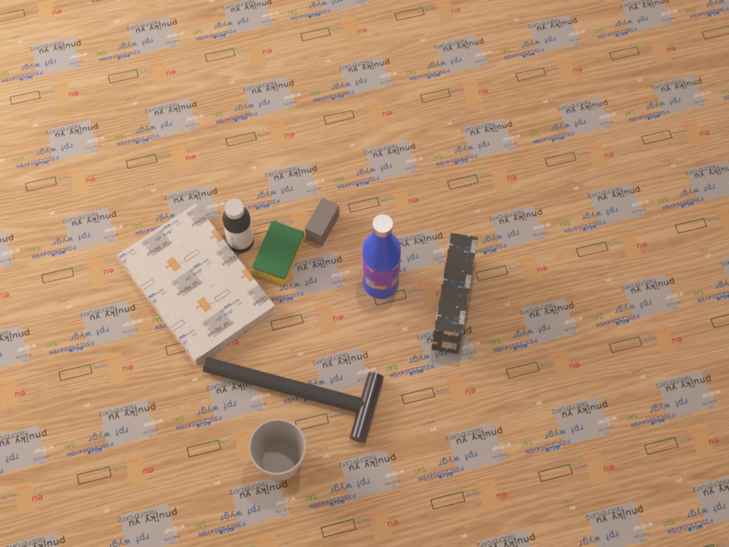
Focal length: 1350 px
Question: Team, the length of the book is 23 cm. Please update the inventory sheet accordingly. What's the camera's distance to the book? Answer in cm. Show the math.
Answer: Real size: about 23.0 cm (as stated)
Endpoints: (156, 229), (237, 337)
Apparent size = sqrt((237 - 156)^2 + (337 - 229)^2) = 135 px
Distance from the camera = focal length * real size / apparent size = 1350 * 23.0 / 135 = 230.0 cm
